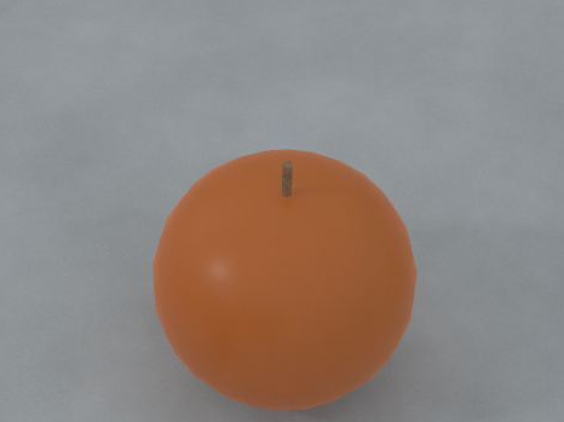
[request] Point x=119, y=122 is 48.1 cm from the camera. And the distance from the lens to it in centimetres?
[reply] 48.1 cm.
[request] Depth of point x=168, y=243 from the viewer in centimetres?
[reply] 36.9 cm.
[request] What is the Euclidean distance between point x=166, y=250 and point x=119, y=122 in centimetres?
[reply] 12.3 cm.
